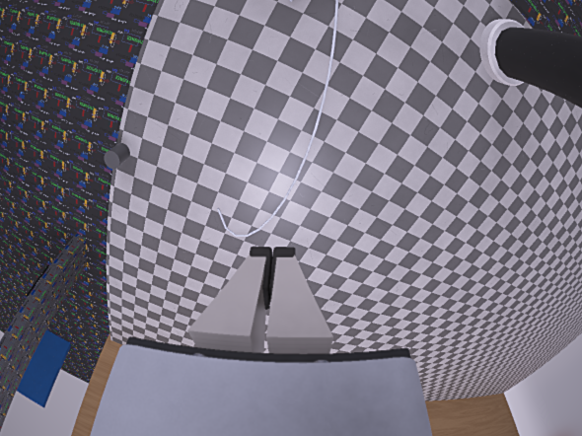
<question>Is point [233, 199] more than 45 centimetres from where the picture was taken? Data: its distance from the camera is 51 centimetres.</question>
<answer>Yes</answer>
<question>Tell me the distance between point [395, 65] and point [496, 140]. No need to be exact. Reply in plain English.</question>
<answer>Measured in 3D, the distance from point [395, 65] to point [496, 140] is 26 centimetres.</answer>
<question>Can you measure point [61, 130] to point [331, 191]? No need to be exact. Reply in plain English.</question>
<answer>Going straight from point [61, 130] to point [331, 191] covers 181 centimetres.</answer>
